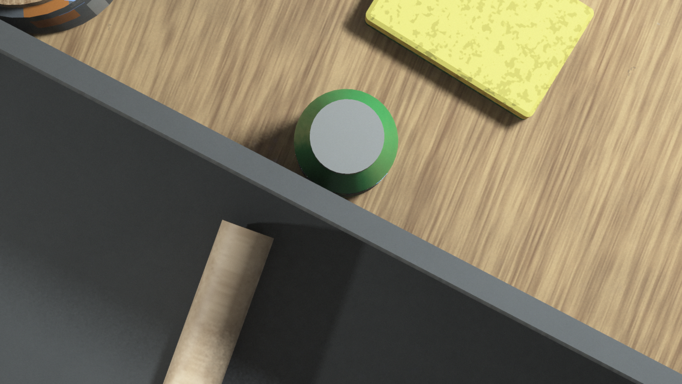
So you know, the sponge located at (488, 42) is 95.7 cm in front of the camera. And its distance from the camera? From what you told me, 95.7 cm.
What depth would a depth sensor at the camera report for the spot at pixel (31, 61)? 81.2 cm from the camera.
